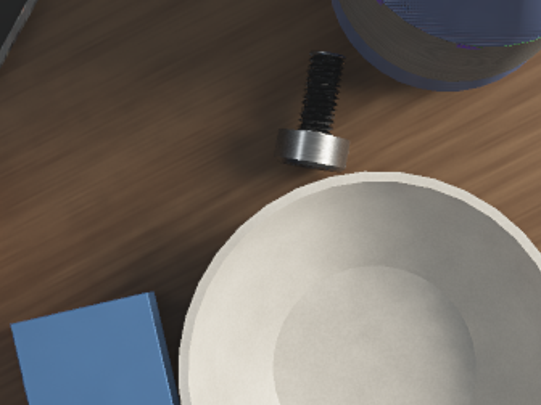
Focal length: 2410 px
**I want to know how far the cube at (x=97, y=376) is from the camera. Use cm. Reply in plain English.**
Roughly 72.1 cm from the viewpoint.

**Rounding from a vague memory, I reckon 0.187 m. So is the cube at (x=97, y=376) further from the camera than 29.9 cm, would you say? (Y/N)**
Y

